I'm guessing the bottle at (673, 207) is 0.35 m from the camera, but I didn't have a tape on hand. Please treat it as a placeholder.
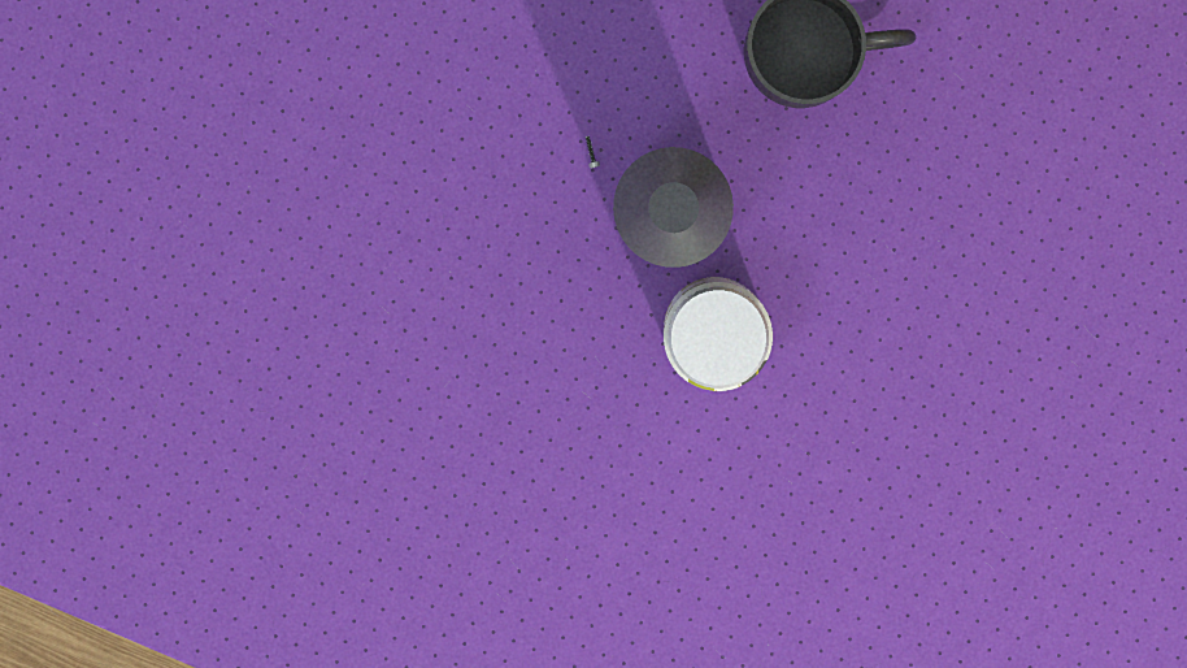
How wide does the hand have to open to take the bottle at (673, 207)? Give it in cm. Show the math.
Distance: about 187.1 cm
Edge pixels: (631, 165), (714, 248)
Size in pixels = sqrt((714 - 631)^2 + (248 - 165)^2) = 117 px
Focal length: about 2990 px
True size = distance * size in pixels / focal length = 187.1 * 117 / 2990 = 7.3 cm
